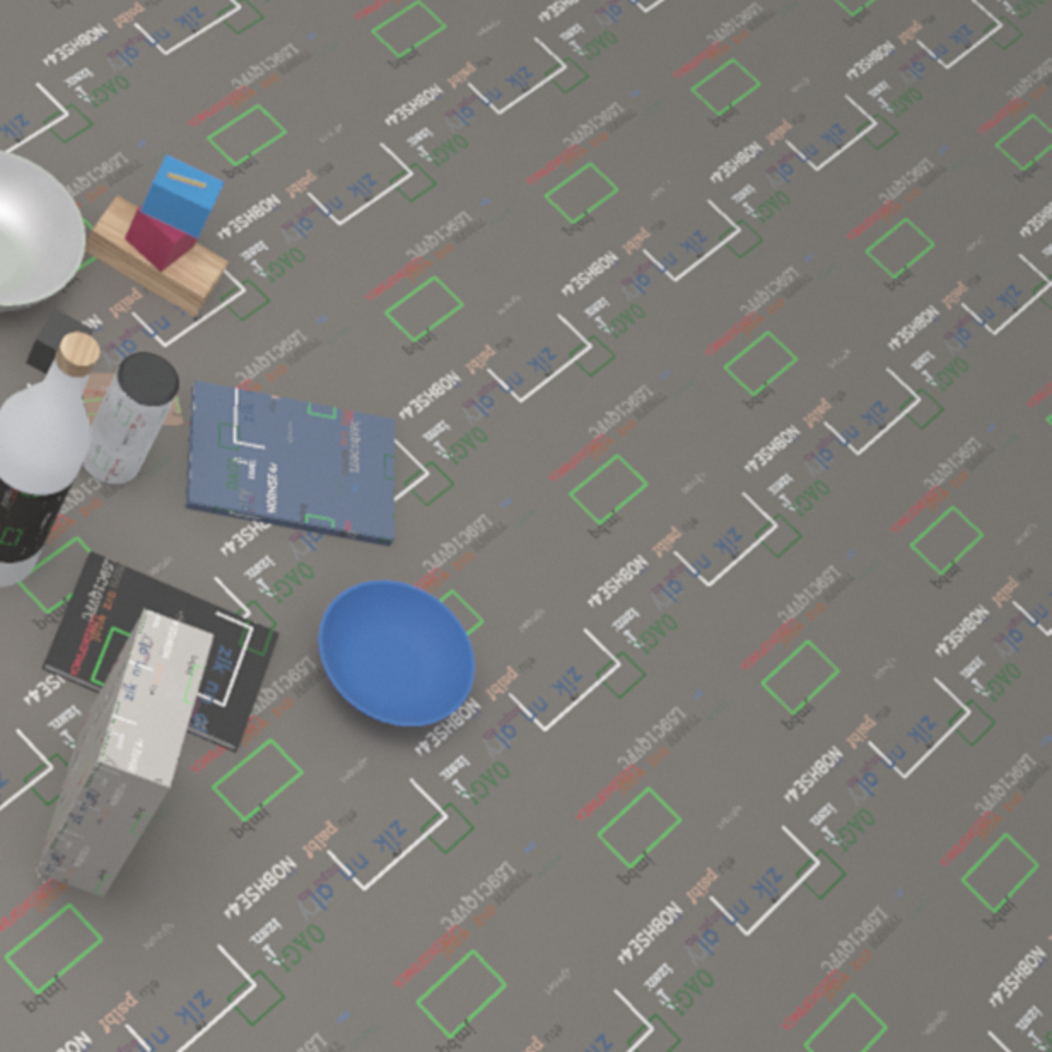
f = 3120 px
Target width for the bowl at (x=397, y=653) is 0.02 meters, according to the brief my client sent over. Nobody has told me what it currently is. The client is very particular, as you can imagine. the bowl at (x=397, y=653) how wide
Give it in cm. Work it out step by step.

Distance ≈ 261.5 cm
Endpoints: (320, 653), (472, 653)
Size in the image = 472 - 320 = 152 px
Real size = distance · size in the image / focal length = 261.5 · 152 / 3120 = 12.7 cm
